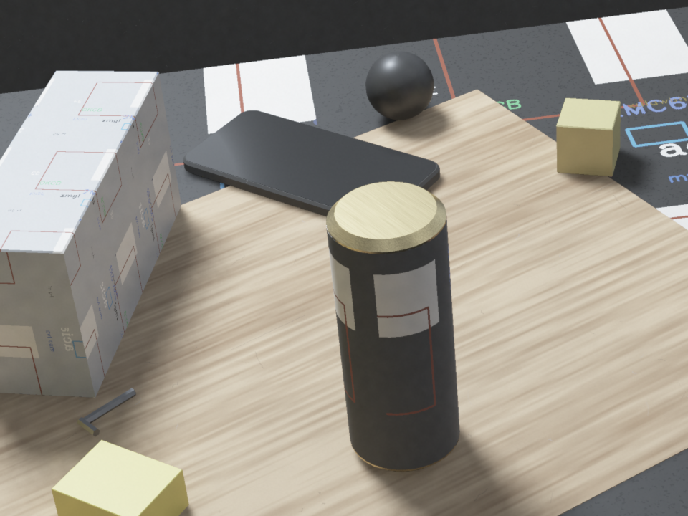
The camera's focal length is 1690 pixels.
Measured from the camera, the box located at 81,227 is 83.2 cm away.
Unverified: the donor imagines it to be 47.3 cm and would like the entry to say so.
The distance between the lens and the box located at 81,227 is 83.2 cm.
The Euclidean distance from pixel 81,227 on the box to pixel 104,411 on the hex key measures 9.4 cm.
